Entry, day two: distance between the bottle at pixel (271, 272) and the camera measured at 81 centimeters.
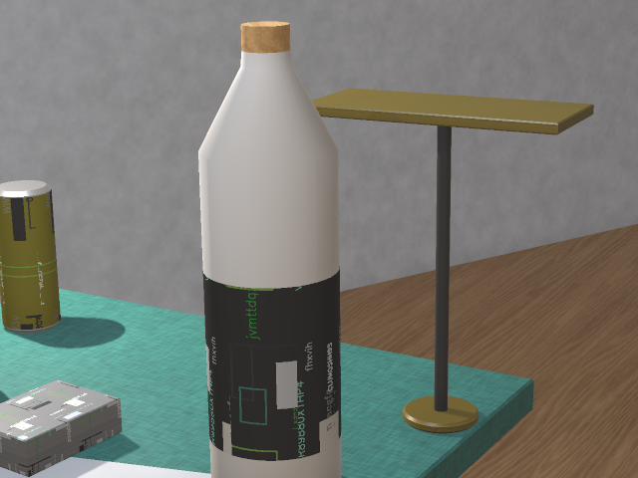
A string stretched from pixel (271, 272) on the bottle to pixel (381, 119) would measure 17 centimeters.
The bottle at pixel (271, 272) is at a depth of 81 centimeters.
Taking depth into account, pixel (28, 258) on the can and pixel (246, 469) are 43 centimeters apart.
